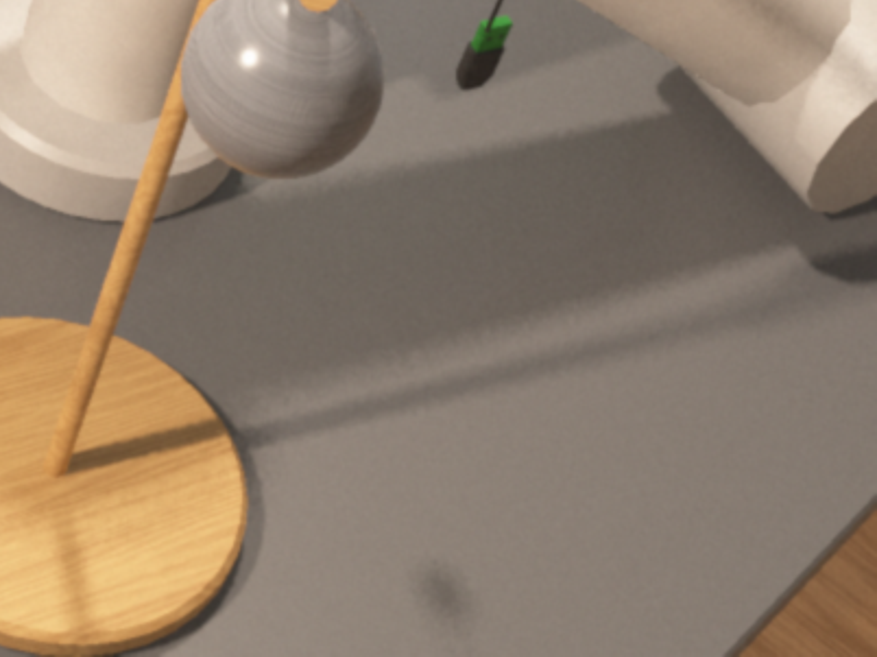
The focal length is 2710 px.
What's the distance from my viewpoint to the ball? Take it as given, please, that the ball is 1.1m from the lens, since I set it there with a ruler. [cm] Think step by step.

Distance = 110.0 cm (as stated)
No estimate is needed, so the answer is 110.0 cm.
